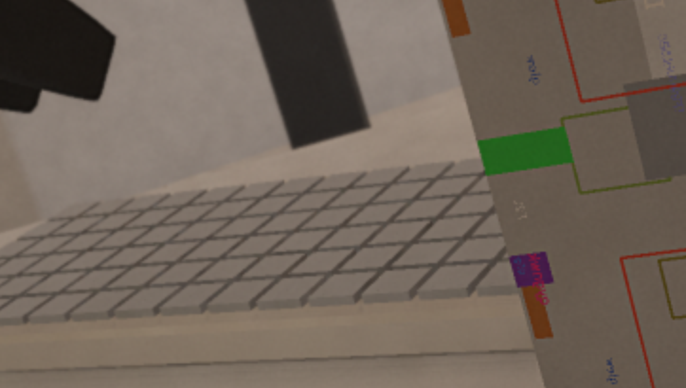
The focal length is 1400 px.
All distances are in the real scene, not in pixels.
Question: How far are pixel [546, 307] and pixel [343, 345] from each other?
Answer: 6.6 inches.

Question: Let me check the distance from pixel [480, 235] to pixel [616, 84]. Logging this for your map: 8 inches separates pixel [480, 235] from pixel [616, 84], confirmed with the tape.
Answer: 8 inches.

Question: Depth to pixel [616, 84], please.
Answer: 8.9 inches.

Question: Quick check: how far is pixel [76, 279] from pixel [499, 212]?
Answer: 11.5 inches.

